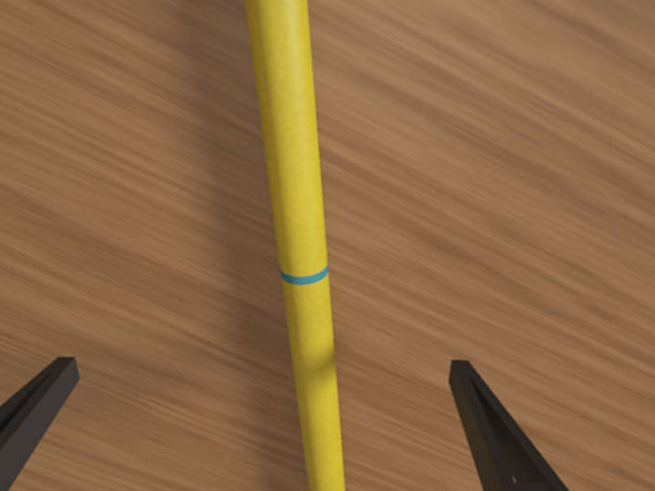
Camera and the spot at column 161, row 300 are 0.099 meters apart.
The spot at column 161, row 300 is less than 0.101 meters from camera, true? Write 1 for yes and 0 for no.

1

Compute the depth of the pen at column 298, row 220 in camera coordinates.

About 0.078 meters.

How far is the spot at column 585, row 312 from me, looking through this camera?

About 0.089 meters.

